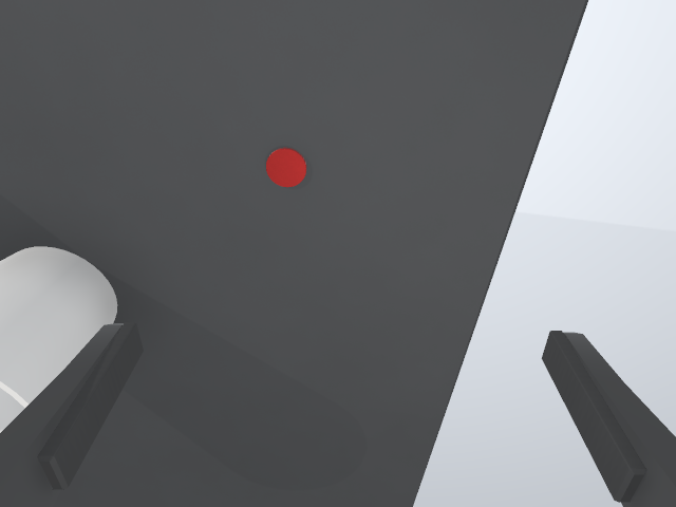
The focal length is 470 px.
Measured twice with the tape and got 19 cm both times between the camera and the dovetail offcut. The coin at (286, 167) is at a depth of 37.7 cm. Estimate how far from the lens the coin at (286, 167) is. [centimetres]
37.7 cm.

